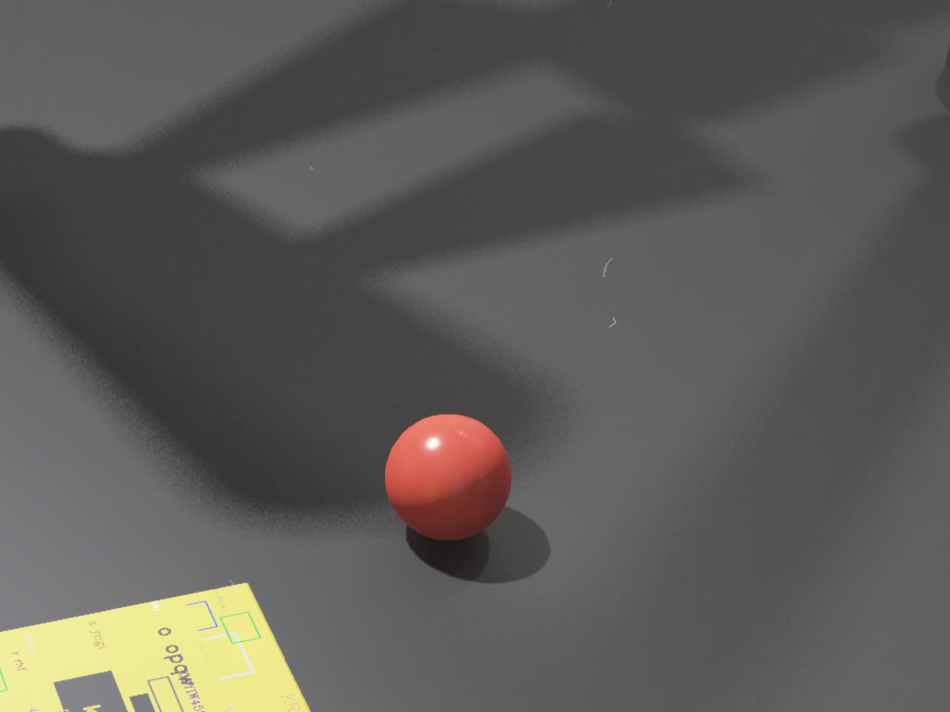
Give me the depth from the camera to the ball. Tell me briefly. 78.4 cm.
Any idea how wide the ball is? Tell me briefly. 4.2 cm wide.
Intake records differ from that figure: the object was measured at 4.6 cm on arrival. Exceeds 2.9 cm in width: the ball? Yes
